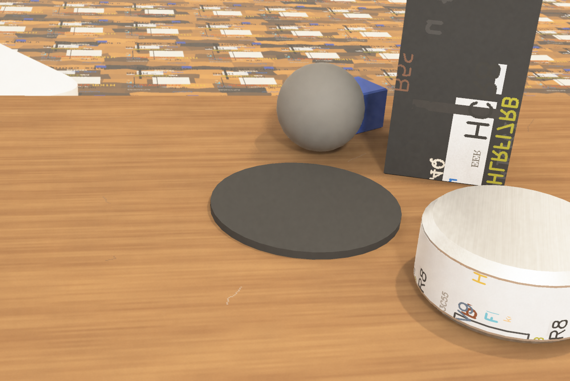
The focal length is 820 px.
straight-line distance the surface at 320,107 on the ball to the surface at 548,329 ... 7.5 inches
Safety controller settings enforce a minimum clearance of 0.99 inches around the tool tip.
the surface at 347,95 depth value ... 18.6 inches
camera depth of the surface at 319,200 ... 17.1 inches
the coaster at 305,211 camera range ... 16.7 inches
